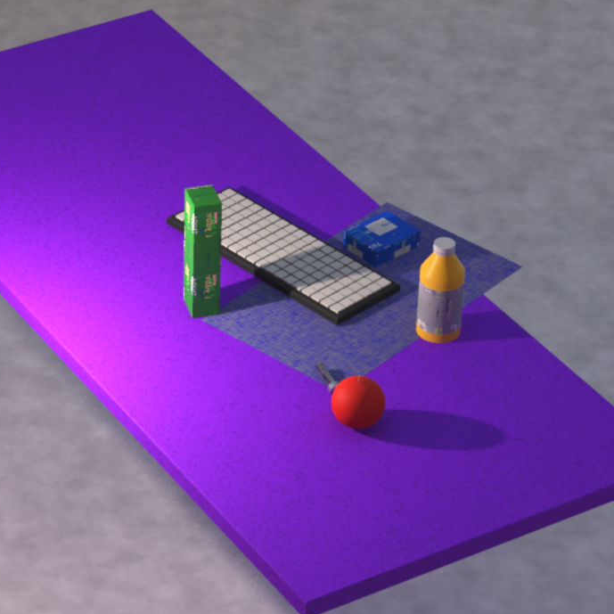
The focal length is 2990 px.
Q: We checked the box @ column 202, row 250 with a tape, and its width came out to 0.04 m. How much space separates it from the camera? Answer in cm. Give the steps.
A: Real size ≈ 4.0 cm (your figure)
Endpoints: (185, 251), (220, 251)
Size in the image = 220 - 185 = 35 px
Depth = focal length * real size / size in the image = 2990 * 4.0 / 35 = 341.7 cm
